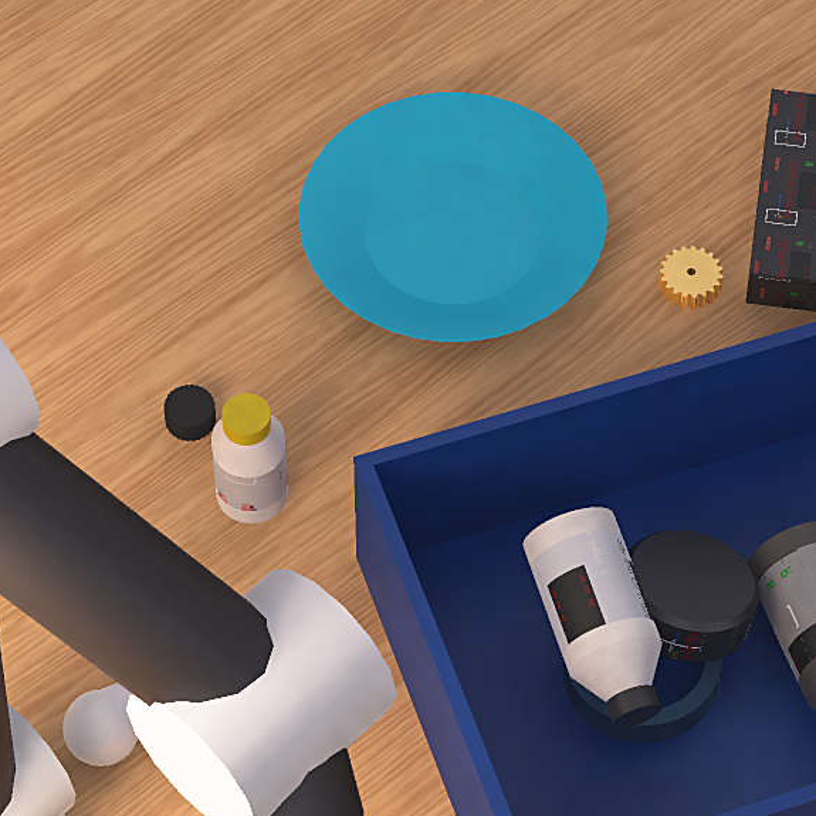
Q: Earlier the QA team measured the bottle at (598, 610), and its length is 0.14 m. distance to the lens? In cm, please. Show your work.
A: Physical size ≈ 14.0 cm (as stated)
Edge pixels: (561, 514), (640, 723)
Size in pixels = √((640 - 561)² + (723 - 514)²) = 223 px
Focal length ≈ 3410 px
Depth = focal length · physical size / size in pixels = 3410 · 14.0 / 223 = 214.1 cm
